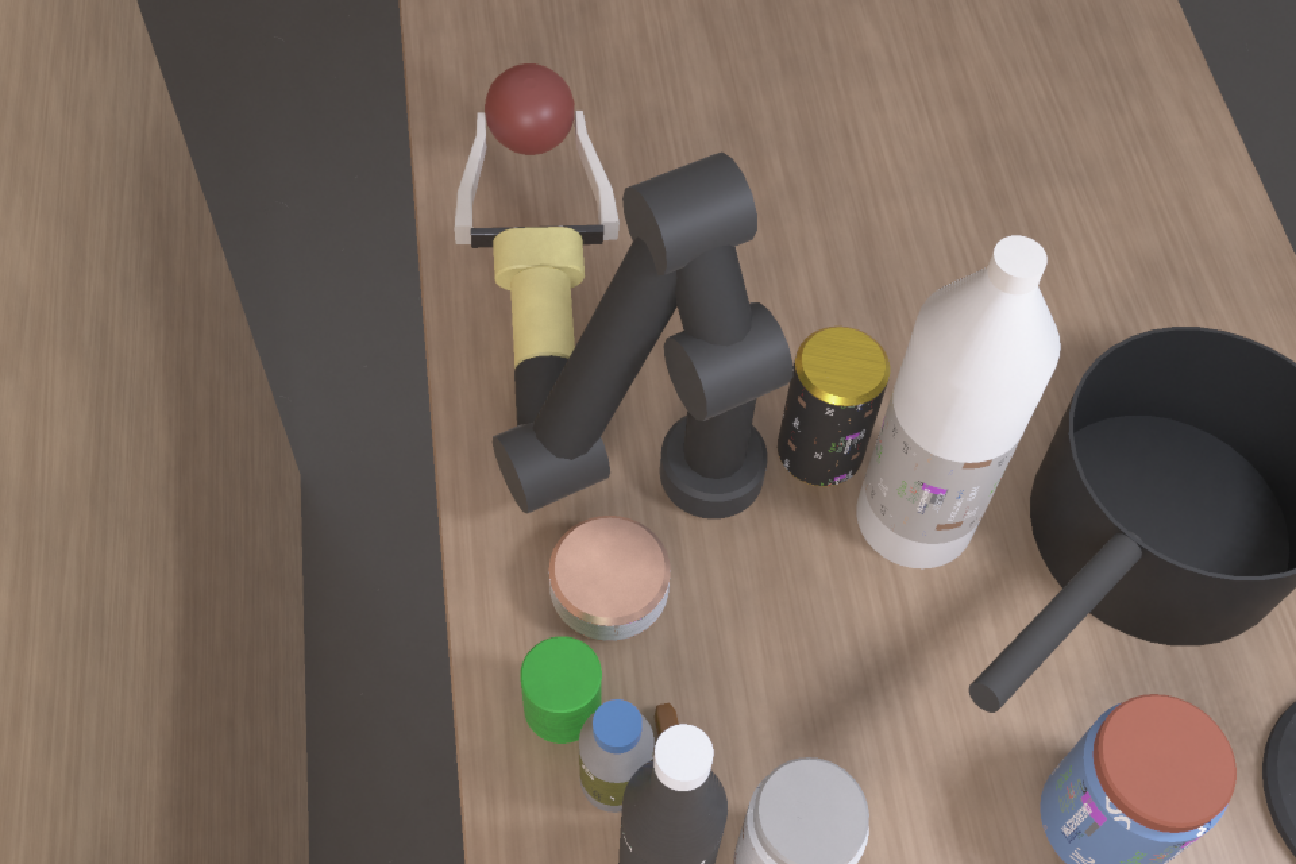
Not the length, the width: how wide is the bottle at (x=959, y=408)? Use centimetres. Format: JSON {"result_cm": 8.5}
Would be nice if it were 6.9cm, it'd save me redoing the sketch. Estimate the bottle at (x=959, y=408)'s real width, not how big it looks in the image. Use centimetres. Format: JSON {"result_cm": 8.5}
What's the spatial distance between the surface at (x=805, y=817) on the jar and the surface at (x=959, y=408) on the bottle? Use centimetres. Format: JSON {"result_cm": 25.9}
